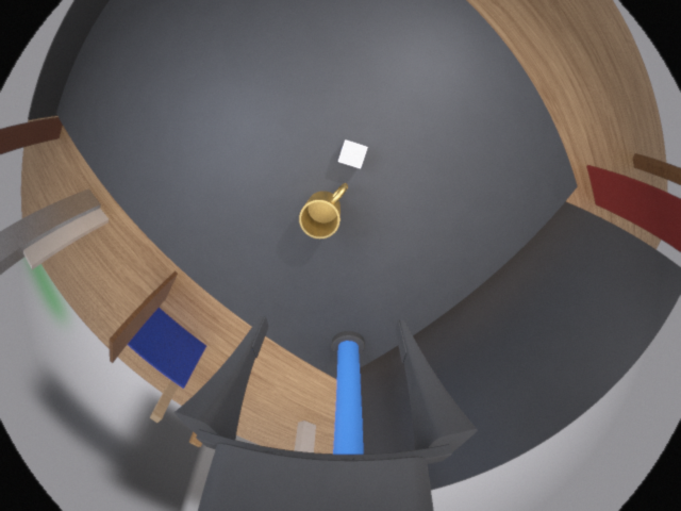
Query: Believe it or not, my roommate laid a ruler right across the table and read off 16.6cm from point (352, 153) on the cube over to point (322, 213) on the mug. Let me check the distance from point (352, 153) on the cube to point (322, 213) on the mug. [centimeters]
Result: The Euclidean distance from point (352, 153) on the cube to point (322, 213) on the mug measures 16.6 centimetres.
